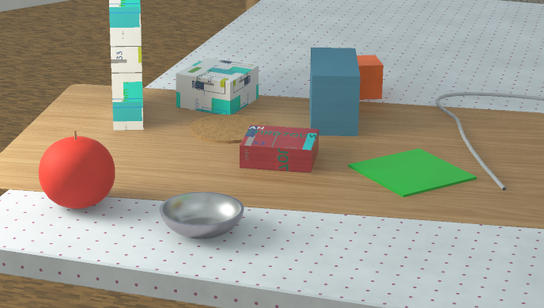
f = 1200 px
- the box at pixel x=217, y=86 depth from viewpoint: 1.53 m.
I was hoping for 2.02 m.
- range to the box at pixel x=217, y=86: 1.53 m.
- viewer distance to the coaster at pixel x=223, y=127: 1.49 m.
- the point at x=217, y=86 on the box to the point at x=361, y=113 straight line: 0.19 m.
